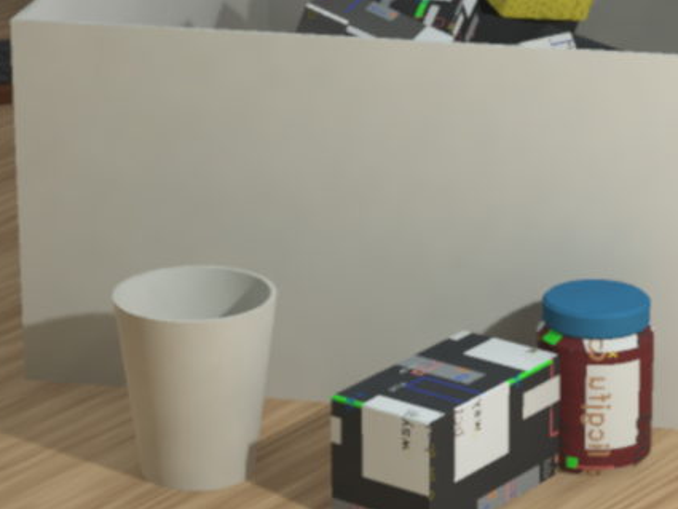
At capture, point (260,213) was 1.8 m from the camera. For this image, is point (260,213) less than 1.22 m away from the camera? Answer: No
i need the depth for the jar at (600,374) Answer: Depth: 1.7 m.
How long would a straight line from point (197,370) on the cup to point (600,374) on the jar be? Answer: 0.22 m
